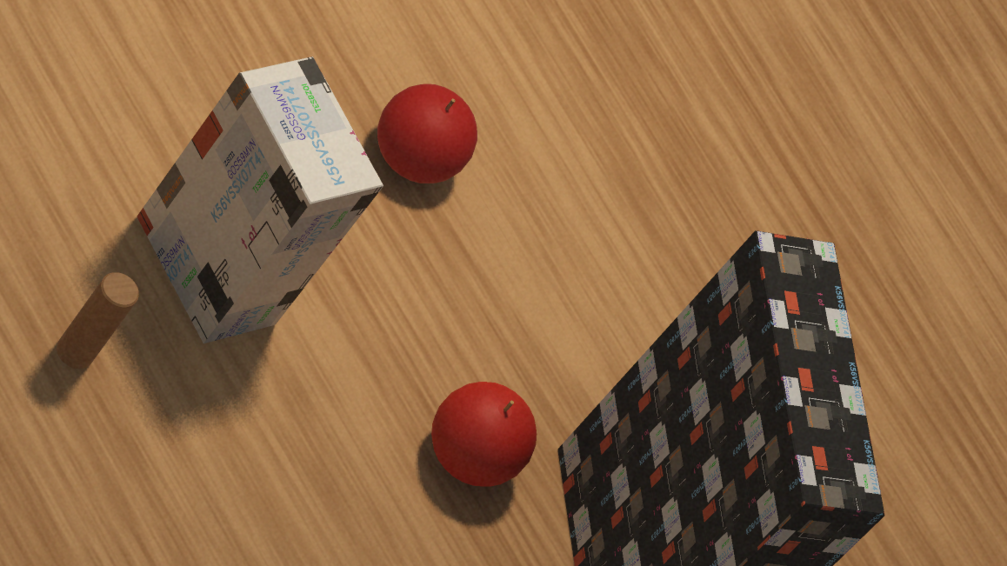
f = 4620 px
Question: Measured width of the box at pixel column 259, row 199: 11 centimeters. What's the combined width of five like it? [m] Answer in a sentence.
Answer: That would be 0.55 m.

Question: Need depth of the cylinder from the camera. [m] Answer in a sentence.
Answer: It's 2.78 m away.

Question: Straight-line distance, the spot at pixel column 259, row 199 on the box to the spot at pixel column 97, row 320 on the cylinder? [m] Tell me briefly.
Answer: 0.12 m

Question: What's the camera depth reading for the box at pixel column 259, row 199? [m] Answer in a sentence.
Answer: That's 2.79 m.

